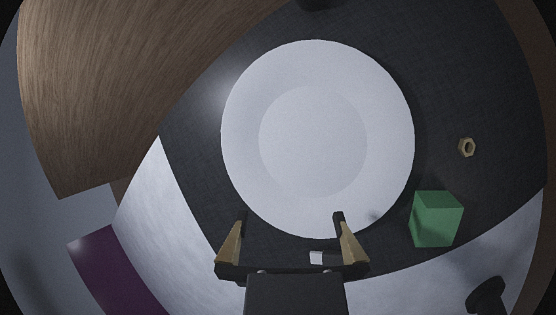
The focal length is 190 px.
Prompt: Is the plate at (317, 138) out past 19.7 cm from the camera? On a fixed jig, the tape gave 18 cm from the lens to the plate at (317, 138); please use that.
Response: No

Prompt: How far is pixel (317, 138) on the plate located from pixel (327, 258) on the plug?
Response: ~14 cm

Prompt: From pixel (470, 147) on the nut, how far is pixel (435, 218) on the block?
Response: ~8.3 cm

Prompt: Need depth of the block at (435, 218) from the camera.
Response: ~11.1 cm

